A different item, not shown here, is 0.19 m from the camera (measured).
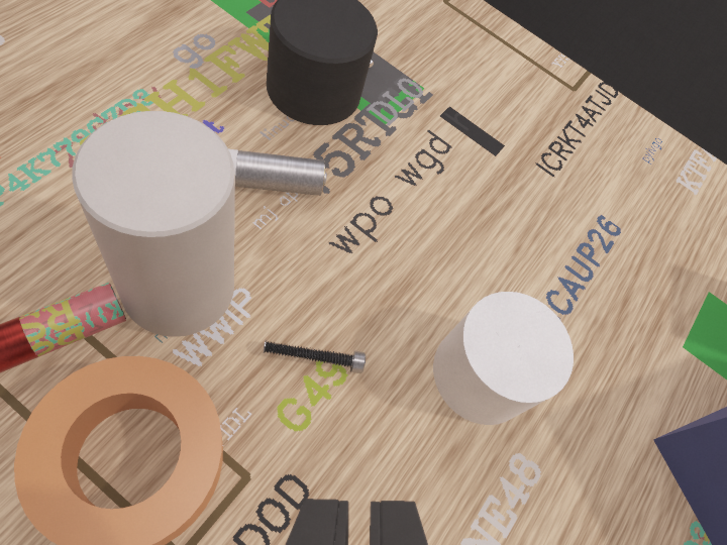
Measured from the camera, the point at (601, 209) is 0.27 m away.
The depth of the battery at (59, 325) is 0.18 m.
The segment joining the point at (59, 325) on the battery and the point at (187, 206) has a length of 0.07 m.
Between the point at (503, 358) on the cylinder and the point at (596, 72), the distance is 1.58 m.
